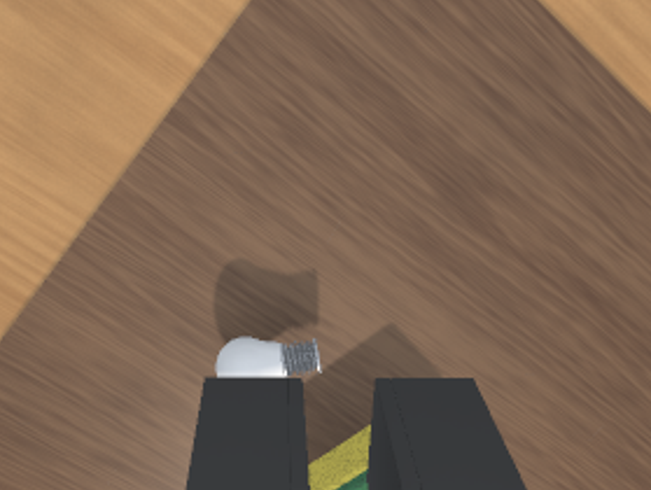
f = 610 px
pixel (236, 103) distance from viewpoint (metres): 0.206
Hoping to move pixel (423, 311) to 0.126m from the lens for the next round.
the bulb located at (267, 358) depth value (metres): 0.229
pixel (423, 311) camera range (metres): 0.247
